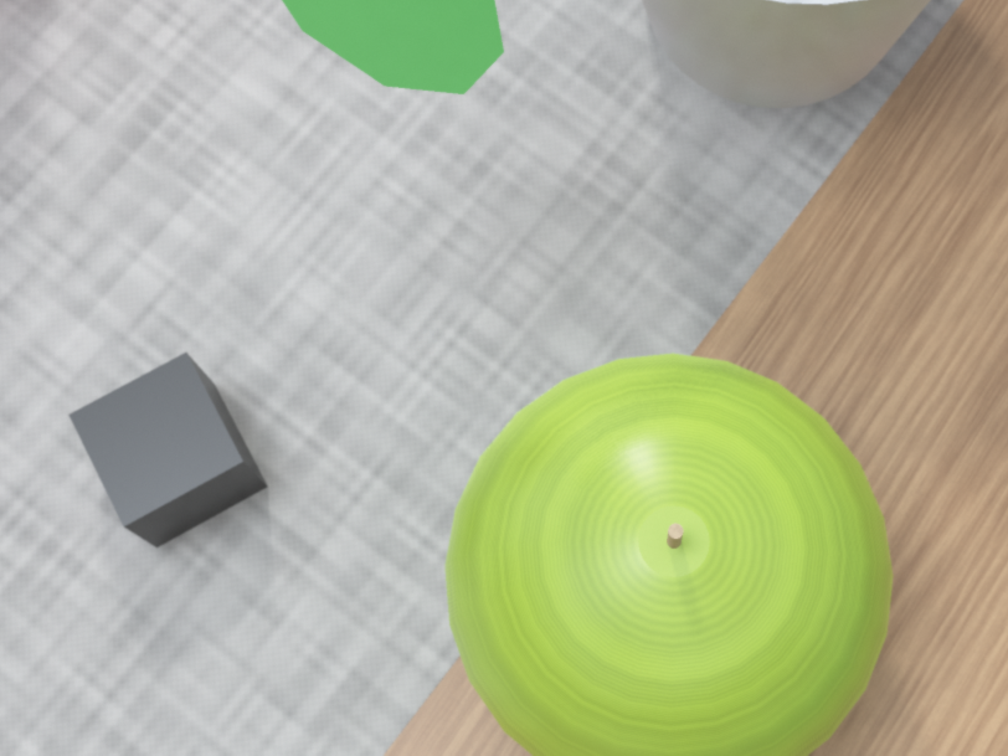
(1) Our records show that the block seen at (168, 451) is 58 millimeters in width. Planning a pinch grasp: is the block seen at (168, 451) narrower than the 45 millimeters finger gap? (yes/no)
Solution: No
